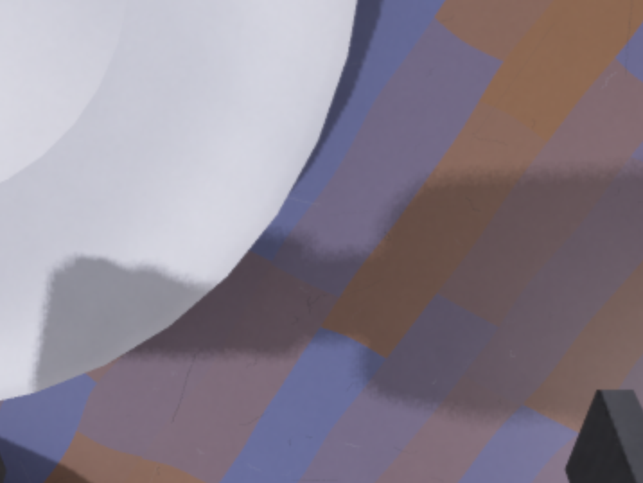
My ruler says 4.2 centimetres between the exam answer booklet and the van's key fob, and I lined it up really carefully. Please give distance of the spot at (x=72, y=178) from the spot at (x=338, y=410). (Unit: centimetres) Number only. 8.2
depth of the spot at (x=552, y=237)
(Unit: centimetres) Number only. 17.5
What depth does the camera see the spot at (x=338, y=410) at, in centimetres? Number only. 18.6
